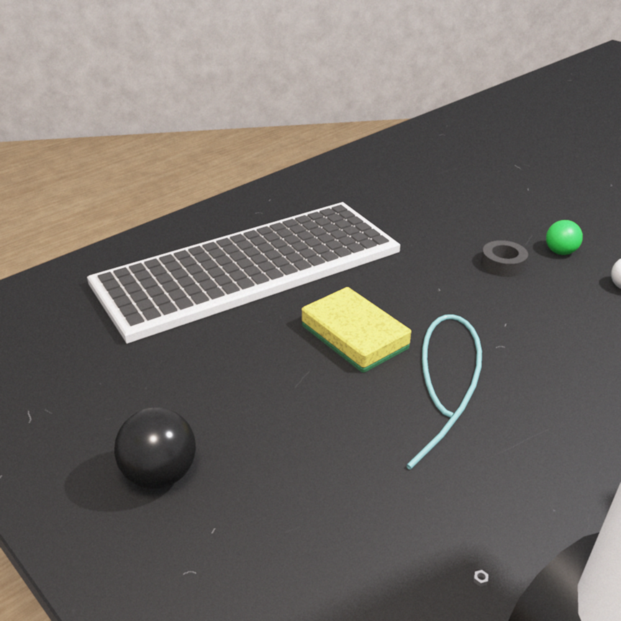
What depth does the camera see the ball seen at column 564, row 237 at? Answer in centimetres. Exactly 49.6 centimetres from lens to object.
49.6 centimetres
